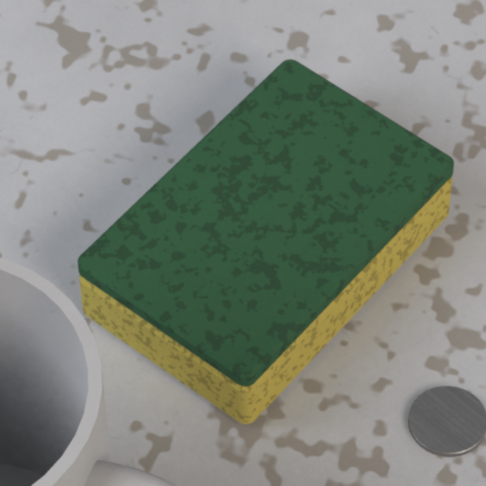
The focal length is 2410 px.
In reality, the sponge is 62 mm wide.
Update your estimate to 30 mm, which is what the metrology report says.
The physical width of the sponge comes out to 30 mm.
